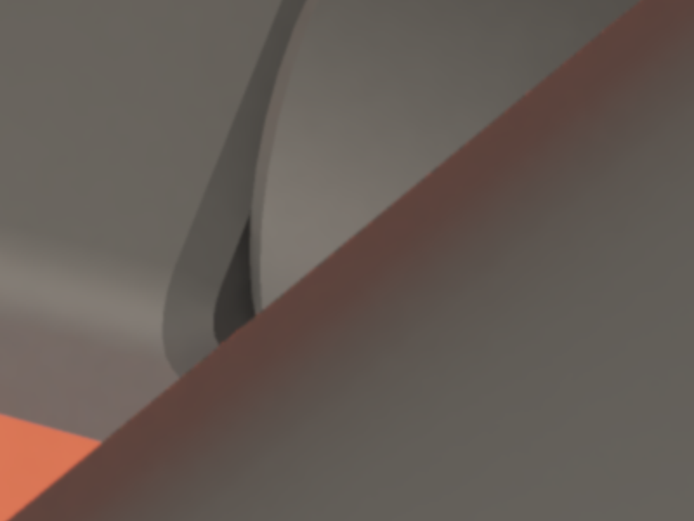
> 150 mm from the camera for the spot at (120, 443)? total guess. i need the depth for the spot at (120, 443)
~495 mm
